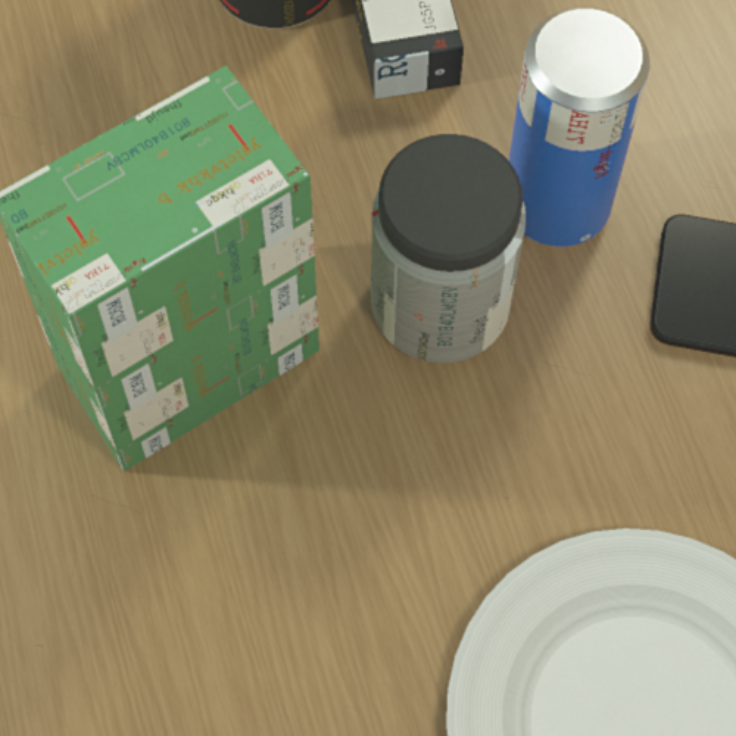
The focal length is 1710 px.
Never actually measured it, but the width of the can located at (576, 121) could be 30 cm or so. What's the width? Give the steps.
Distance from the camera: about 74.6 cm
Endpoints: (515, 112), (629, 141)
Apparent span = sqrt((629 - 515)^2 + (141 - 112)^2) = 118 px
Actual span = distance from the camera * apparent span / focal length = 74.6 * 118 / 1710 = 5.1 cm
